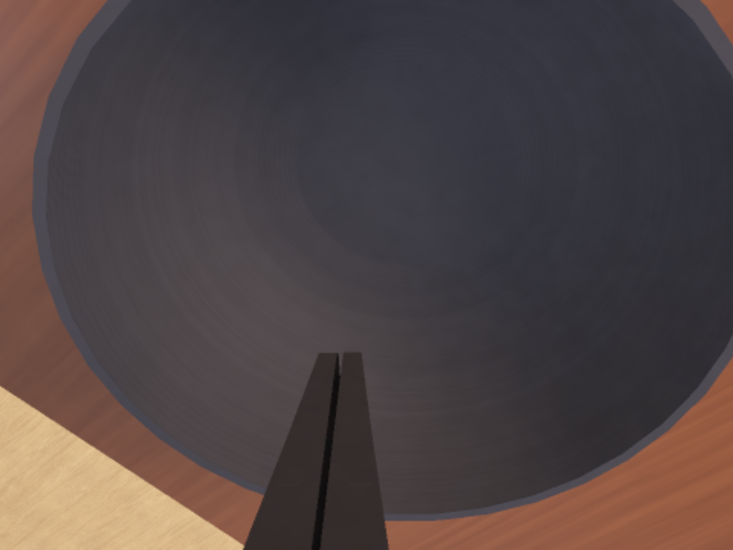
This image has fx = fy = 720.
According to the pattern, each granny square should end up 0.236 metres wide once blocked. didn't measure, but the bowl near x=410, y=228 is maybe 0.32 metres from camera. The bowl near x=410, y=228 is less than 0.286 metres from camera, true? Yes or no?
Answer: Yes.
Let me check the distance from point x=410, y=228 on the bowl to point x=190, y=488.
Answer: Somewhere around 0.158 metres.
